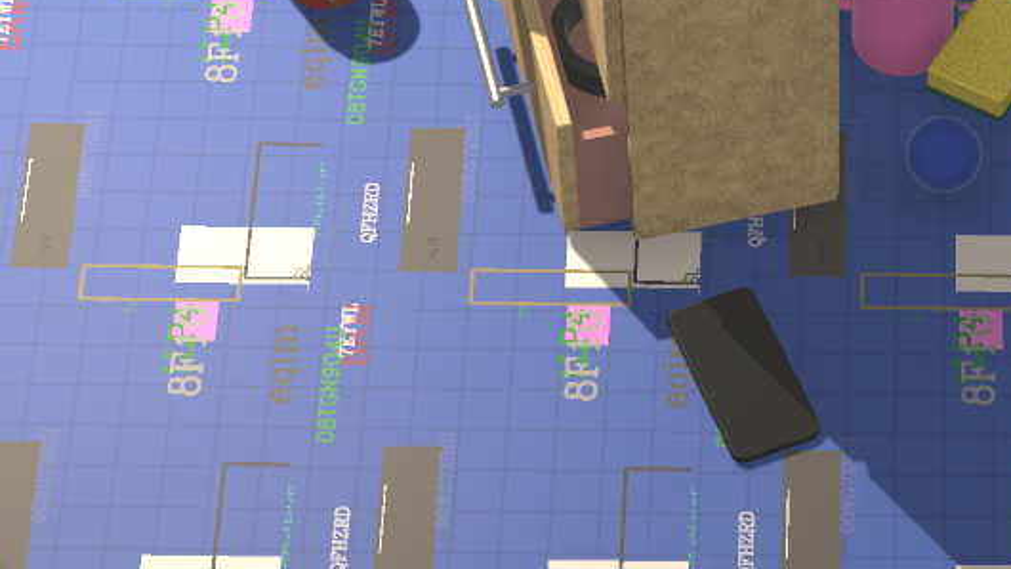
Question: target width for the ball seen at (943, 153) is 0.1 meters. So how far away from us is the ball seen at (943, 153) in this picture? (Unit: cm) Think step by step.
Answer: True size ≈ 5.6 cm
Opposite edges: (907, 154), (981, 154)
Apparent size = 981 - 907 = 74 px
Focal length ≈ 4760 px
Depth = focal length * true size / apparent size = 4760 * 5.6 / 74 = 360.2 cm
